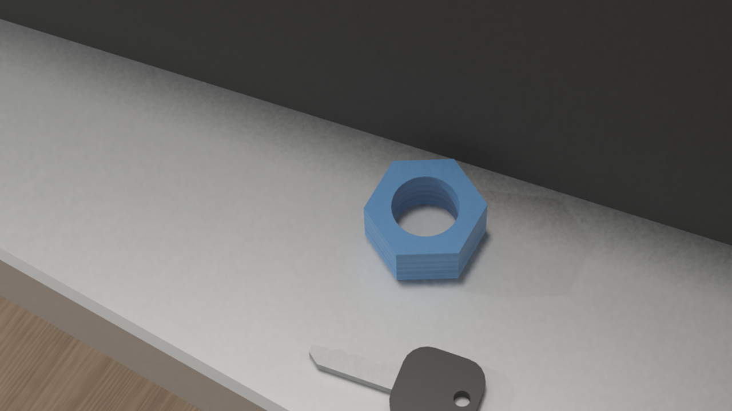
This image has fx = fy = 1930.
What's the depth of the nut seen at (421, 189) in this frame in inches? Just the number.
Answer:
18.5
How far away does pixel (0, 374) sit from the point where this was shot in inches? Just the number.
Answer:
57.8
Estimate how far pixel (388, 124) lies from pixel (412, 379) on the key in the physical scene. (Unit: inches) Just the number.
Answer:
2.7
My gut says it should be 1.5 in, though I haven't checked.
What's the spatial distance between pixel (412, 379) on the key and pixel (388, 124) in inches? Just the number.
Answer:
2.7
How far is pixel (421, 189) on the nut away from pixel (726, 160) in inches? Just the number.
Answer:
3
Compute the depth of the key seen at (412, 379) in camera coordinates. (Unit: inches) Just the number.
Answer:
17.7
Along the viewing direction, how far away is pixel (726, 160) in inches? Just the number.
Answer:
17.2
